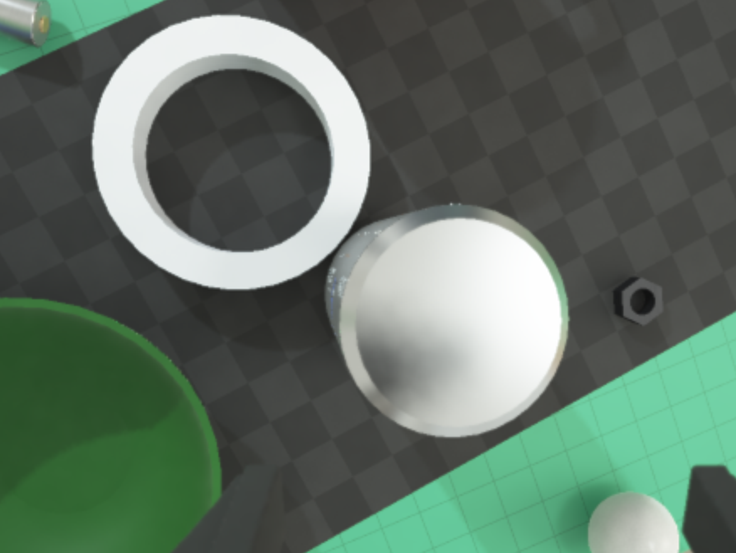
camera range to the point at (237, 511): 4.2 inches
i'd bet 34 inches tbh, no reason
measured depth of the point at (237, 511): 4.2 inches
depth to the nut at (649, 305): 12.8 inches
